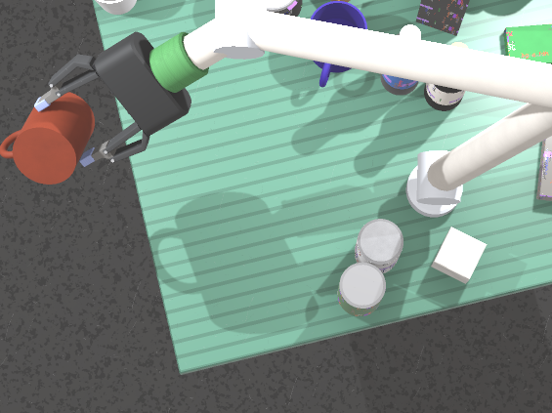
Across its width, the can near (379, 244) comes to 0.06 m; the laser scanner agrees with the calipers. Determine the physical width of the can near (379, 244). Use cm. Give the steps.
Actual size = 6.0 cm (from the question)
So the width is 6.0 cm.
